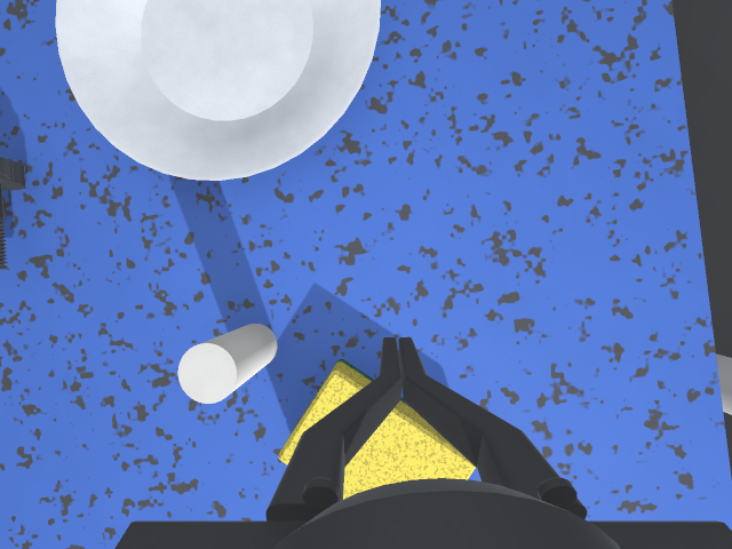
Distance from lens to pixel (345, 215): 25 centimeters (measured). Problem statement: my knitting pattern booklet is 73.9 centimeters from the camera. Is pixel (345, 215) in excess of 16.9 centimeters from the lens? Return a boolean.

True

